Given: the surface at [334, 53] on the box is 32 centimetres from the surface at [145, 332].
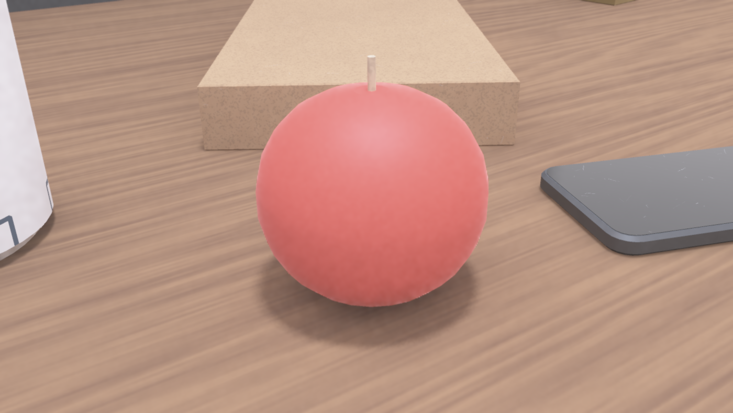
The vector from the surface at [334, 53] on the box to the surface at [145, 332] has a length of 32 centimetres.
